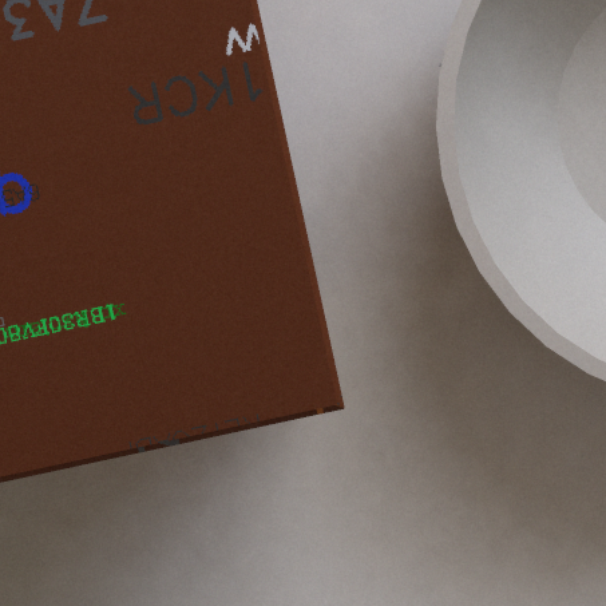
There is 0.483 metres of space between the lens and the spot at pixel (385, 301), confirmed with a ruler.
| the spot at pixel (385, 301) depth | 0.483 metres |
